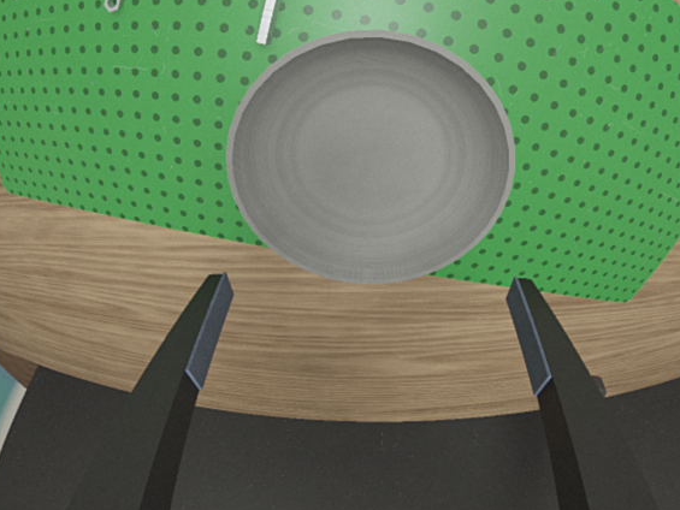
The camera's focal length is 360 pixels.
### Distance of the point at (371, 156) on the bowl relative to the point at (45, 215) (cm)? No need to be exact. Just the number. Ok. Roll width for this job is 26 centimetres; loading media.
27

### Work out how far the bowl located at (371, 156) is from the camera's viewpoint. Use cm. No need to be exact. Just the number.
17

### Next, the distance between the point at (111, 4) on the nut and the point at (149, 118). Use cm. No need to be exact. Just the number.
7

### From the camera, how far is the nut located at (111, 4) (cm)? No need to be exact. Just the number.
12

